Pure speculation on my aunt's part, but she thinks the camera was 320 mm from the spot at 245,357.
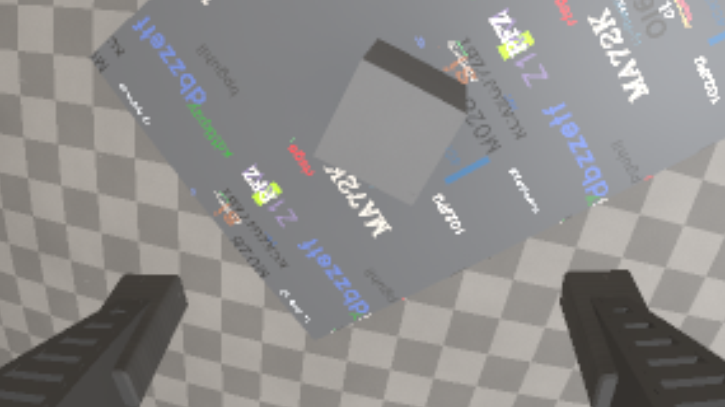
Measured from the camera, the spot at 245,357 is 261 mm away.
